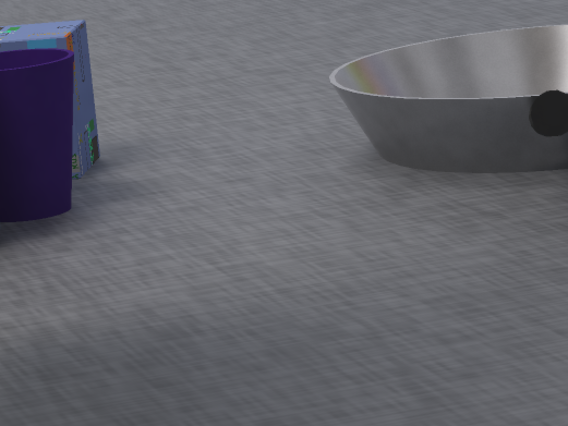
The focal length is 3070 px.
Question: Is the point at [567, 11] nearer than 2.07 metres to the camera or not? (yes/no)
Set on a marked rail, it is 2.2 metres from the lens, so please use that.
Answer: no

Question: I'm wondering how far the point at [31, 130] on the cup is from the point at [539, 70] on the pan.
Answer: 0.35 metres

